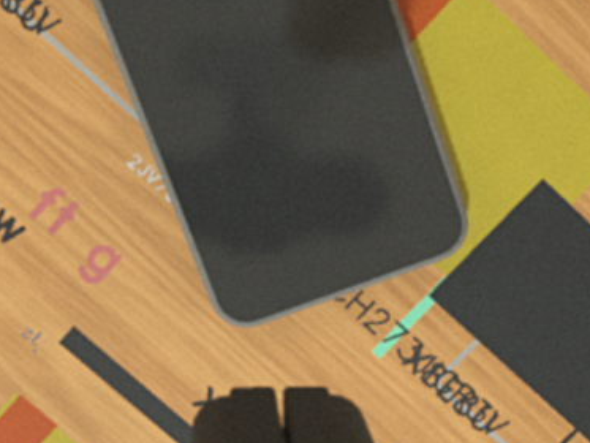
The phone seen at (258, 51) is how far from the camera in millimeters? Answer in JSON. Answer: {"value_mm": 212}
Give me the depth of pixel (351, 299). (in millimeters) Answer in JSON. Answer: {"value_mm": 235}
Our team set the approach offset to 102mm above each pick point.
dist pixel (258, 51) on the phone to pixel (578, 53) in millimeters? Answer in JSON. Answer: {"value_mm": 87}
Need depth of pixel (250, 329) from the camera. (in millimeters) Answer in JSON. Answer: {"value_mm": 234}
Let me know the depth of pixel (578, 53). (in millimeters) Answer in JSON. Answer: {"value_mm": 226}
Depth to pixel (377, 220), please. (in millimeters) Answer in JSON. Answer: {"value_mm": 222}
